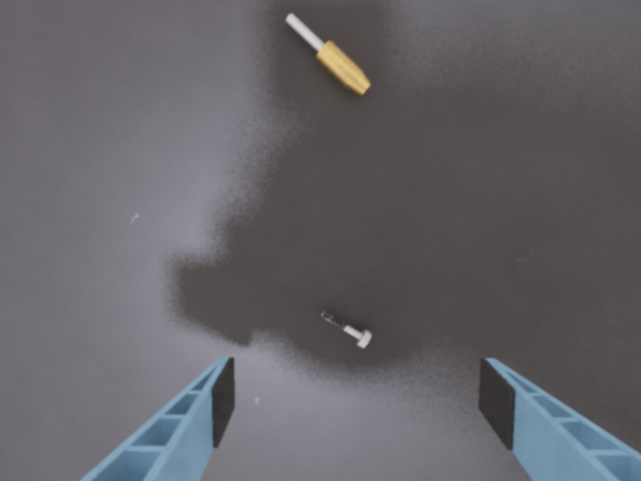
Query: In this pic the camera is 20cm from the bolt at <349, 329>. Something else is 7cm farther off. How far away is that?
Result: 27cm
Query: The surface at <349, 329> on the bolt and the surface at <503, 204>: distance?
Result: 8.1cm
